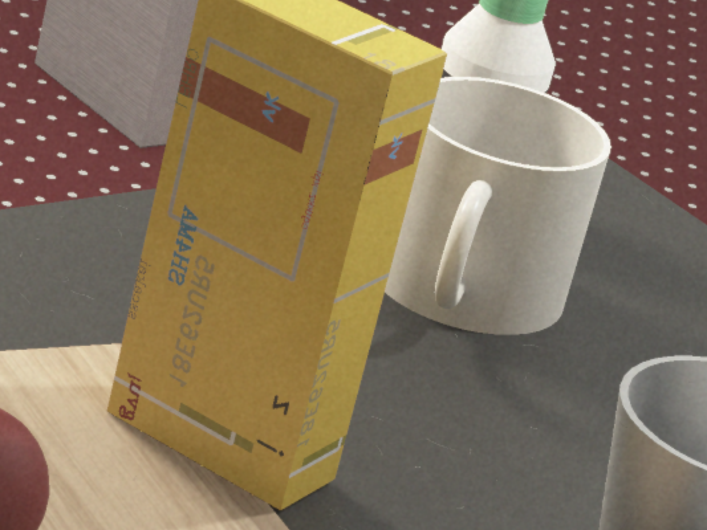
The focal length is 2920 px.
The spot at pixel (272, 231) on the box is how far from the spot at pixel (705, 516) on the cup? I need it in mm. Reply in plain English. Looks like 187 mm.
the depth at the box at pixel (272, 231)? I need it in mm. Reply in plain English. 1058 mm or so.
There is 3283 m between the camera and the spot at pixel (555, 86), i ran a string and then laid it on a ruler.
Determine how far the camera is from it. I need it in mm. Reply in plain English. That 3283 m doesn't fit this picture. I'd estimate 3283 mm.
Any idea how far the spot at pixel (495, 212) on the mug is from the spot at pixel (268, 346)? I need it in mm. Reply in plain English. 192 mm
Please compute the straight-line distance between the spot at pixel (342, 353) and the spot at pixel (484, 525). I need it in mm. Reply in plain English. Roughly 96 mm in a straight line.
